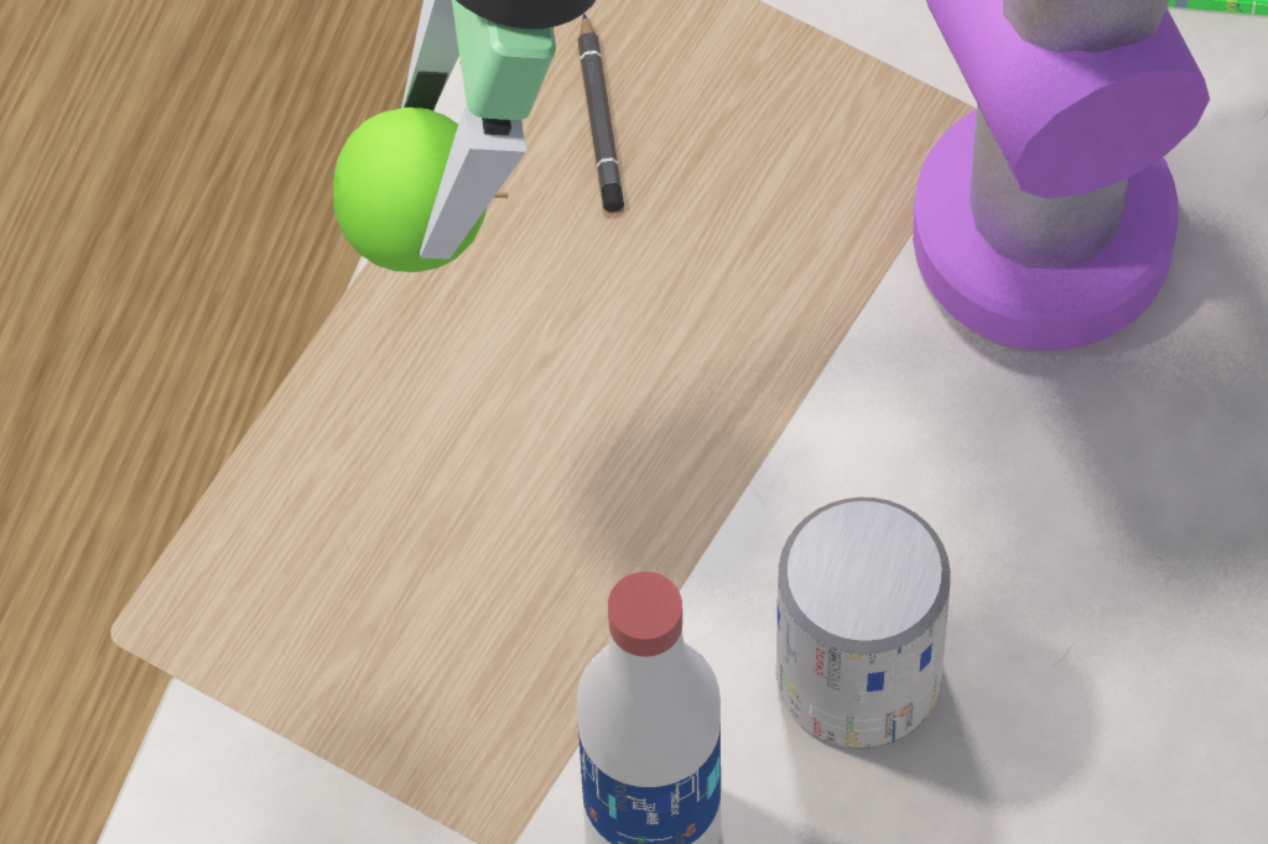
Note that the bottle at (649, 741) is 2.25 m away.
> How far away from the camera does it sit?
2.25 m from the camera.
